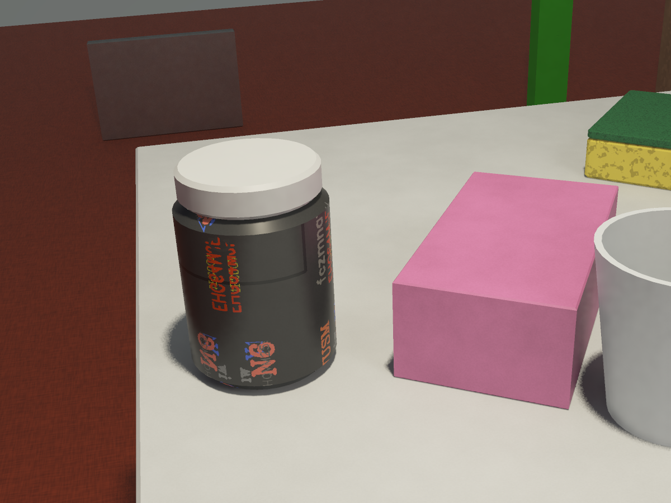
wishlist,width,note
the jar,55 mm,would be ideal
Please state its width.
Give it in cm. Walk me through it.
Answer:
Depth ≈ 40.3 cm
Edge pixels: (179, 269), (332, 258)
Span in pixels = sqrt((332 - 179)^2 + (269 - 258)^2) = 153 px
Focal length ≈ 900 px
True span = depth * span in pixels / focal length = 40.3 * 153 / 900 = 6.9 cm
